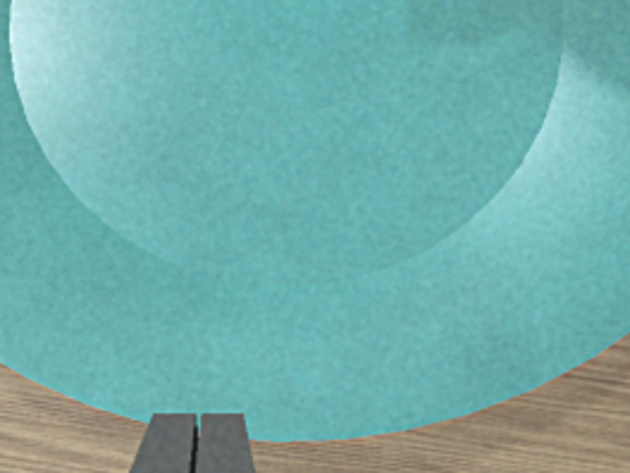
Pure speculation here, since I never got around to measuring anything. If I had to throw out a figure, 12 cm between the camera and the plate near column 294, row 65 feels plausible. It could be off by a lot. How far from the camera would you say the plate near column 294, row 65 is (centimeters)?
Approximately 15.7 cm.
